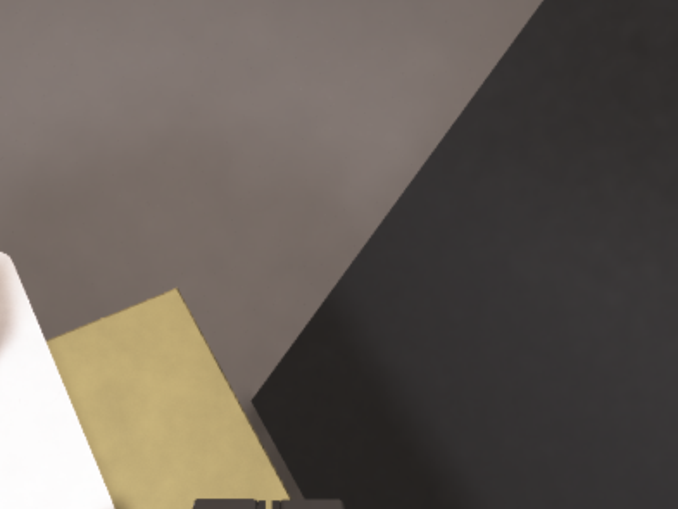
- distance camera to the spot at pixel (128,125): 1453 millimeters
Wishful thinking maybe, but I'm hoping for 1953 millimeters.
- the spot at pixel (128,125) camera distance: 1453 millimeters
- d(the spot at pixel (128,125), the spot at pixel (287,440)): 870 millimeters
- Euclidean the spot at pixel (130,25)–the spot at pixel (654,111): 1556 millimeters
